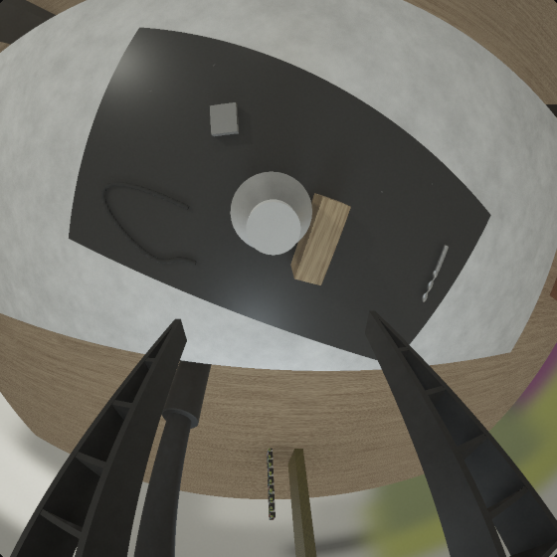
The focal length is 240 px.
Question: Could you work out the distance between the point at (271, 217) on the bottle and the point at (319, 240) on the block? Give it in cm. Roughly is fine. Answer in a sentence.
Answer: The vector from the point at (271, 217) on the bottle to the point at (319, 240) on the block has a length of 16 centimetres.

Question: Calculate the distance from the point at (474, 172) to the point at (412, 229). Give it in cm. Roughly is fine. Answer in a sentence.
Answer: From the point at (474, 172) to the point at (412, 229) it is 16 centimetres.

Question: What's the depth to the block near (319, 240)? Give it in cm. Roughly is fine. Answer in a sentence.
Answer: The distance between the lens and the block near (319, 240) is 27 centimetres.

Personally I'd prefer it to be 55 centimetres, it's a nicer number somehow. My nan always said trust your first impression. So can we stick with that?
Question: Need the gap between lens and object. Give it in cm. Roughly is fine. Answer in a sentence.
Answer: The distance between the lens and the block near (319, 240) is 27 centimetres.

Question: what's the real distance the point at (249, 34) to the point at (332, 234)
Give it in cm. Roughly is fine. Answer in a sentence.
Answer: The vector from the point at (249, 34) to the point at (332, 234) has a length of 29 centimetres.

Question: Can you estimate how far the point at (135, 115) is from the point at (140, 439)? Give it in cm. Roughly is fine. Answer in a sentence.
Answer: The segment joining the point at (140, 439) and the point at (135, 115) has a length of 35 centimetres.

